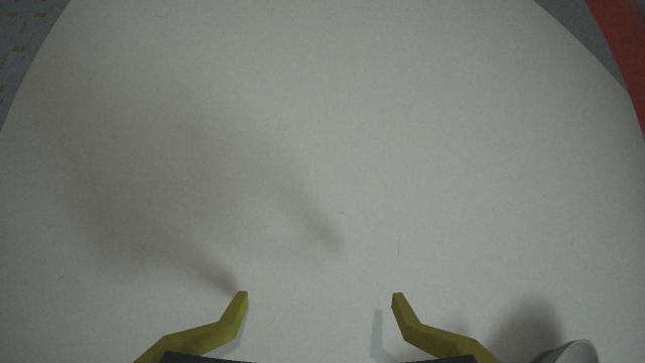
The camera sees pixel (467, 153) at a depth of 0.234 m.
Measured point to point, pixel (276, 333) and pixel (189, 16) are 0.209 m apart.
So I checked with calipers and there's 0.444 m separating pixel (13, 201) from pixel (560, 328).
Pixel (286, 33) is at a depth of 0.209 m.
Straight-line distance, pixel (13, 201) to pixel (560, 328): 0.444 m.
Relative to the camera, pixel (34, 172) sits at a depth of 0.128 m.
